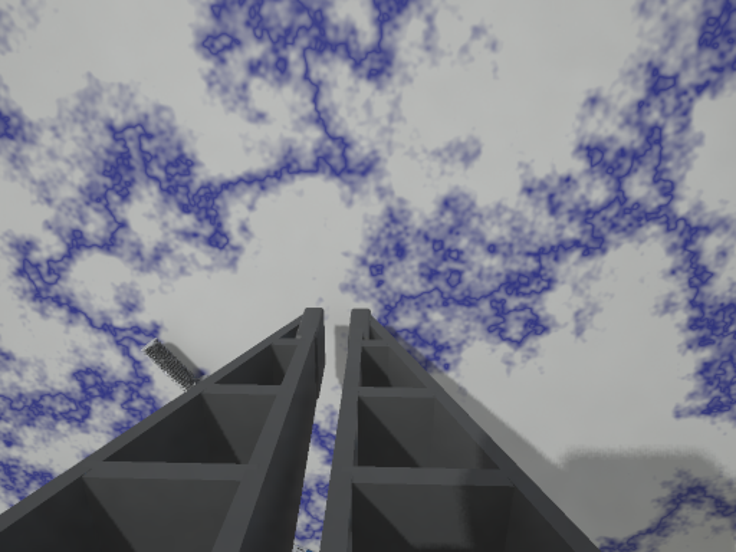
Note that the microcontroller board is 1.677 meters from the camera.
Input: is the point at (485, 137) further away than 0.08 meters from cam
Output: yes
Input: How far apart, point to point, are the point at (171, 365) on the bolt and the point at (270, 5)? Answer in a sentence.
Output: As the crow flies, the point at (171, 365) on the bolt to the point at (270, 5) is 0.105 meters.
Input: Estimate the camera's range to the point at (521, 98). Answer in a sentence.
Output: Seen from the camera, the point at (521, 98) lies at a depth of 0.119 meters.
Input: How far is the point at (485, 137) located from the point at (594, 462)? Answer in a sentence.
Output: The segment joining the point at (485, 137) and the point at (594, 462) has a length of 0.12 meters.
